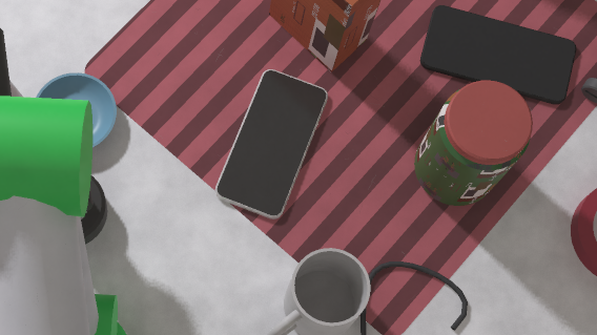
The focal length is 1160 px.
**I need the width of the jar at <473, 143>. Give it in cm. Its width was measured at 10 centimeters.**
10

